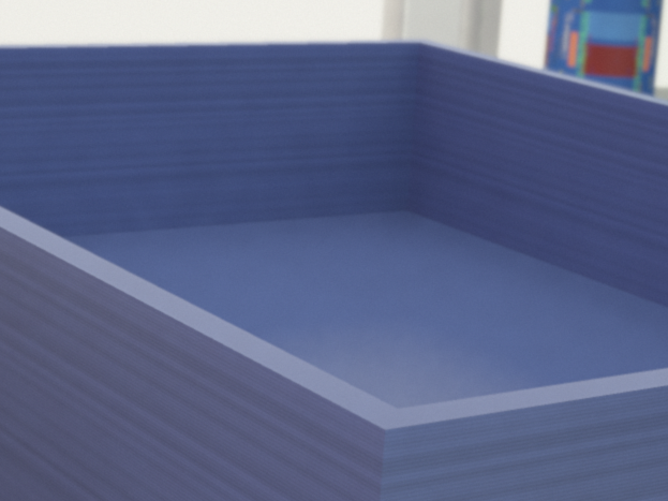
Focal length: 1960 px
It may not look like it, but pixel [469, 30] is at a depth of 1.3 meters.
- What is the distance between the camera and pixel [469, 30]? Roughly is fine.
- 1.3 meters
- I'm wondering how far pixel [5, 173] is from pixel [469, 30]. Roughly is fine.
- 0.98 meters
